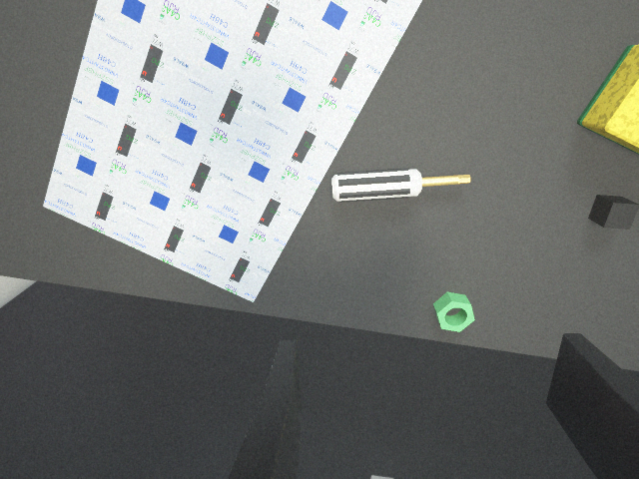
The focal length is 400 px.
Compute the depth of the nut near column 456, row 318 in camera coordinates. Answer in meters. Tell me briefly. The camera is 0.39 metres from the nut near column 456, row 318.
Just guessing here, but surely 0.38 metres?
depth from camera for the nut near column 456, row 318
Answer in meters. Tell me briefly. Somewhere near 0.39 metres.
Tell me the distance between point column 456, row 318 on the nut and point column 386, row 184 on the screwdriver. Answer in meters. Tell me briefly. My estimate is 0.163 metres.
